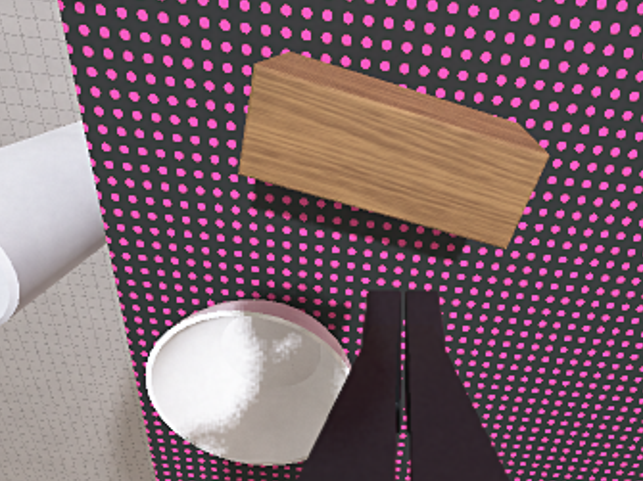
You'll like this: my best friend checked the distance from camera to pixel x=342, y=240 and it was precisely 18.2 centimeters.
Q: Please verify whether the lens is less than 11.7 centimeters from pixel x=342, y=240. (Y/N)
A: N
